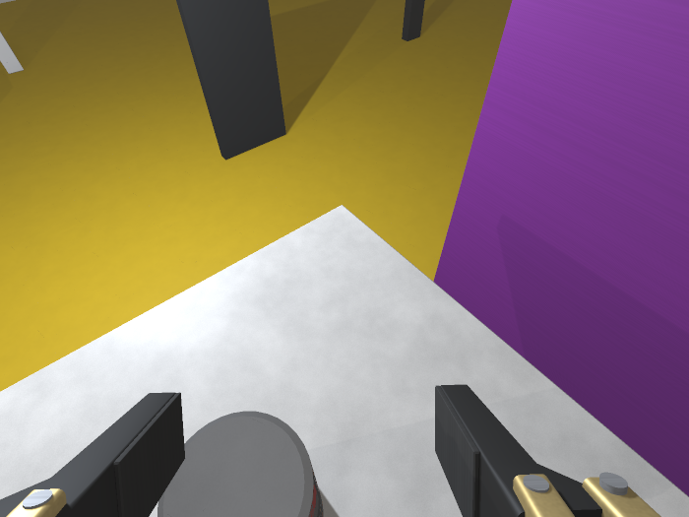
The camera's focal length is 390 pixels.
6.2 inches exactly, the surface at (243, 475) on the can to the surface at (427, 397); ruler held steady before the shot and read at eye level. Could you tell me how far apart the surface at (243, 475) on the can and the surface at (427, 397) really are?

6.2 inches

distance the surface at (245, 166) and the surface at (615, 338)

52.7 inches

